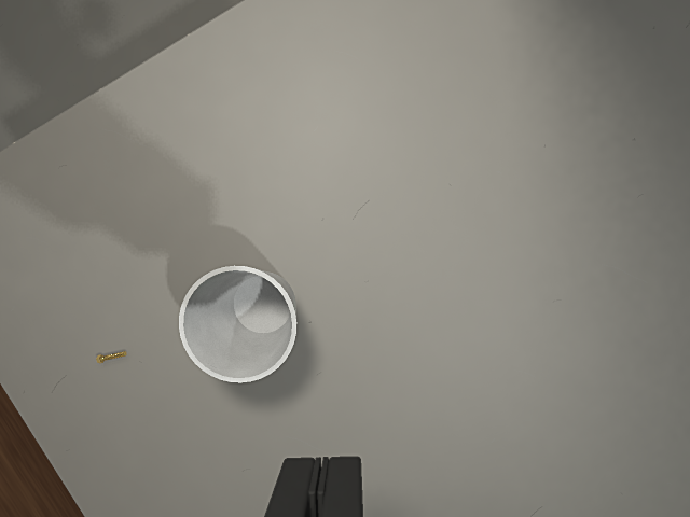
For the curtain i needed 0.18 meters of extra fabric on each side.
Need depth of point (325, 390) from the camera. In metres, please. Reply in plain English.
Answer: Depth: 0.349 meters.
